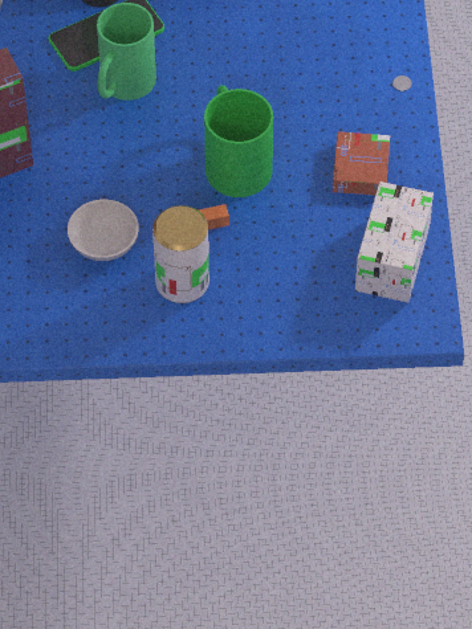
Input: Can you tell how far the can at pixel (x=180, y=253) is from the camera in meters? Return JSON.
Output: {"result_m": 2.84}
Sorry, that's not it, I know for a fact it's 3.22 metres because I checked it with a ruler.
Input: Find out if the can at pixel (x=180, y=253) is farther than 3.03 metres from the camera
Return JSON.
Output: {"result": true}
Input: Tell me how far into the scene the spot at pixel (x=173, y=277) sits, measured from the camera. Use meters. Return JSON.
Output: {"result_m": 3.27}
